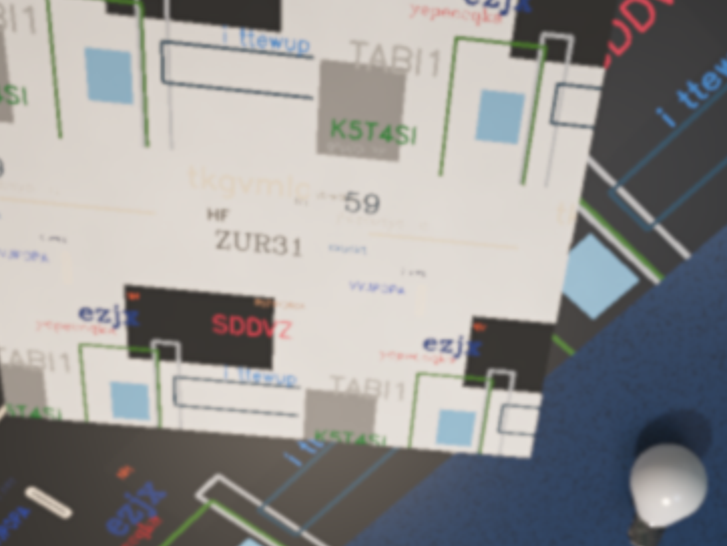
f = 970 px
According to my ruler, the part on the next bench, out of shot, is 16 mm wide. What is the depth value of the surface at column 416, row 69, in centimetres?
Somewhere near 32.3 cm.

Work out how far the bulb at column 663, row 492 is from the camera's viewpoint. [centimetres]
Its depth is about 36.3 cm.

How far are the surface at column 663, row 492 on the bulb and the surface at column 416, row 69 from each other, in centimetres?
Roughly 18.5 cm in a straight line.

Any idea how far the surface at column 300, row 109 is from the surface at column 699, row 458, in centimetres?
They're about 21.4 cm apart.

